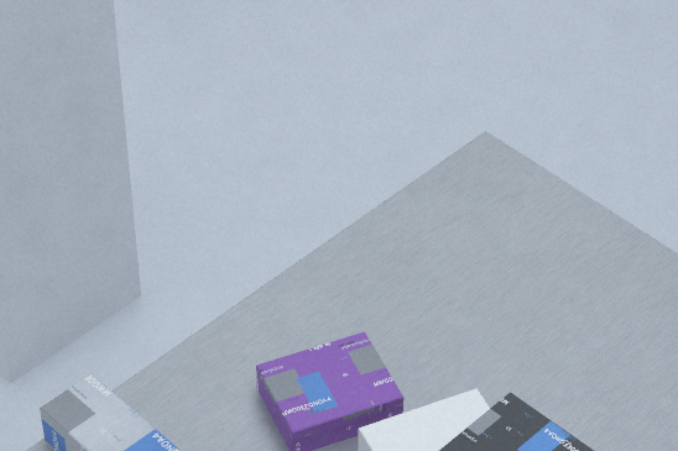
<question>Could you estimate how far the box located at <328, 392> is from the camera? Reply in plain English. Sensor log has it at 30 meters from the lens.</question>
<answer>30 meters can't be right. It looks like about 1.35 meters.</answer>
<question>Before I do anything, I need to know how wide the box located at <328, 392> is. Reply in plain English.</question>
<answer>About 0.09 meters.</answer>
